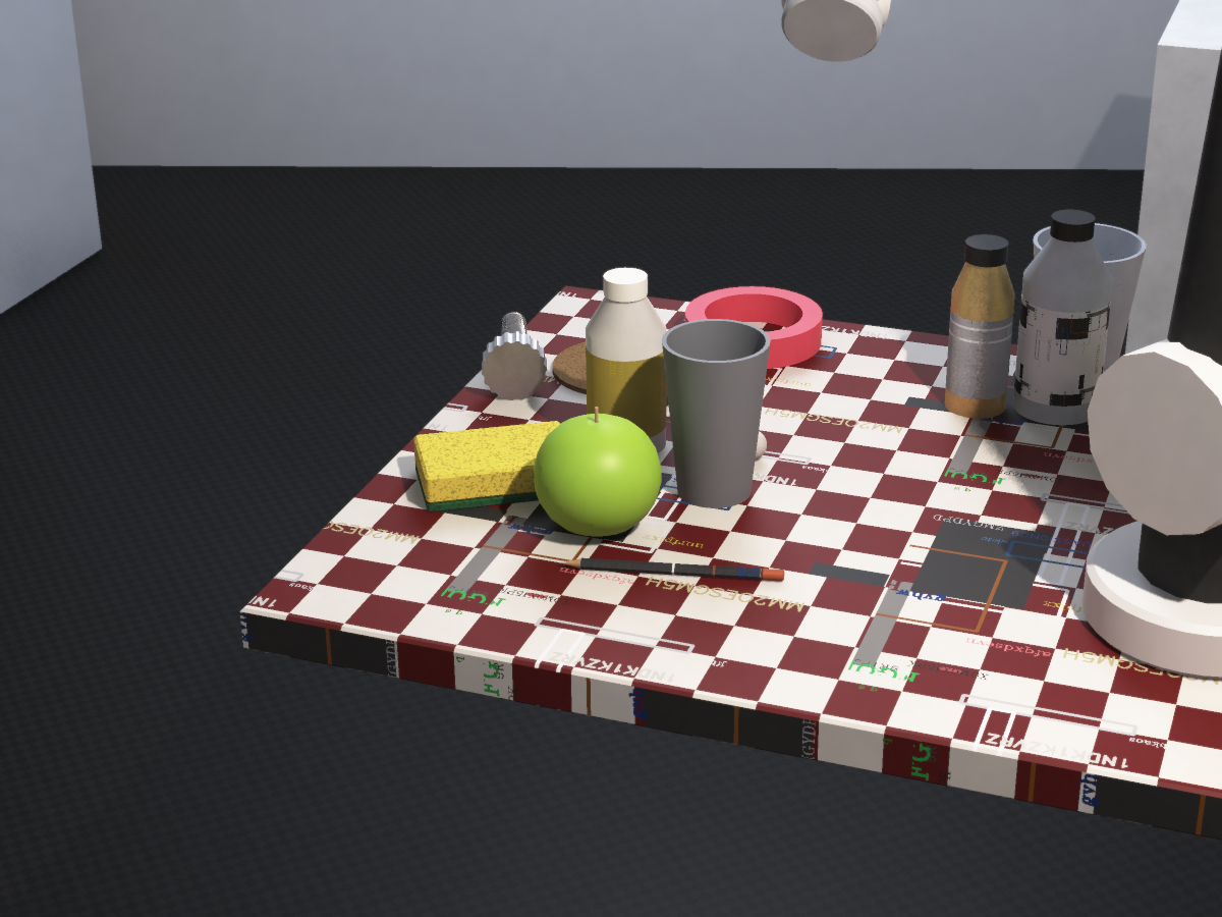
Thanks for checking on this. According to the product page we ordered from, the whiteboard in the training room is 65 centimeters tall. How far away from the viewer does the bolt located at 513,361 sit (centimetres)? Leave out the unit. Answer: 159
